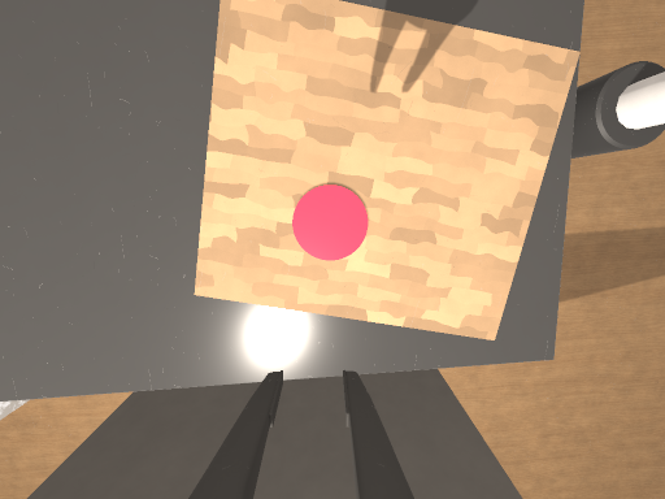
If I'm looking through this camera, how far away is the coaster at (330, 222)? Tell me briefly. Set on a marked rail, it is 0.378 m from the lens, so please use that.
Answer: The depth is 0.378 m.
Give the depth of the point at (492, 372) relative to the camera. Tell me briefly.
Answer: That's 1.255 m.
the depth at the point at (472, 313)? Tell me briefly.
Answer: 0.412 m.
